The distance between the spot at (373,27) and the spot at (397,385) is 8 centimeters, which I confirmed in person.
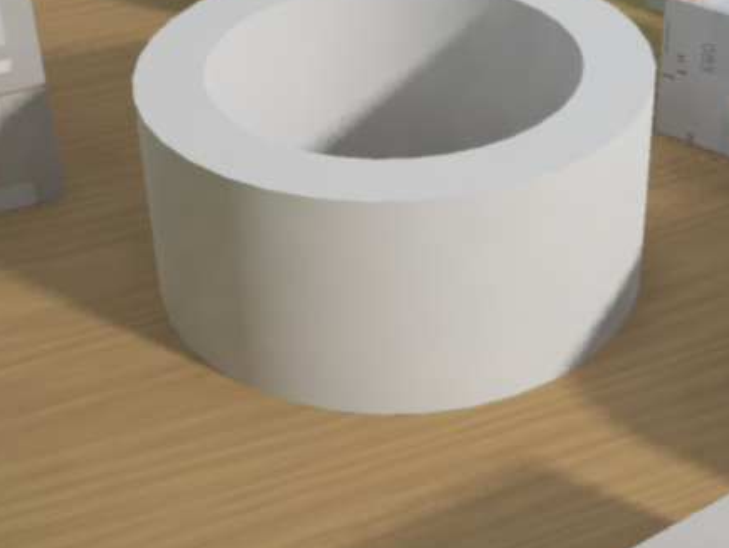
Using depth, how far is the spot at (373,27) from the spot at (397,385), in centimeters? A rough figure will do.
8
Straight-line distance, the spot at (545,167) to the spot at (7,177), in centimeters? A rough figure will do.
12
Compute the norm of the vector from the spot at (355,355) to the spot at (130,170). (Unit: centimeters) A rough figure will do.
9
